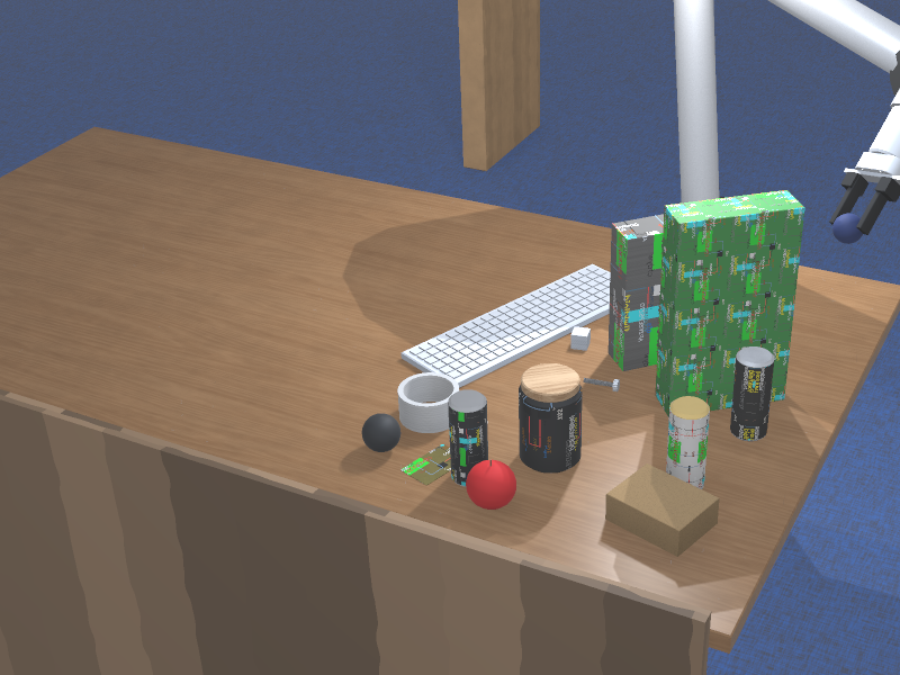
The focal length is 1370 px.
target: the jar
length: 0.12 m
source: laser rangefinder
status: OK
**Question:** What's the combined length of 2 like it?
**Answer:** 0.24 m

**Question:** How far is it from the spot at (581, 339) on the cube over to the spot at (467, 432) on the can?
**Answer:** 0.32 m

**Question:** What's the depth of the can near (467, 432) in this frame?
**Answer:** 1.46 m

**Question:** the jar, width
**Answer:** 0.07 m

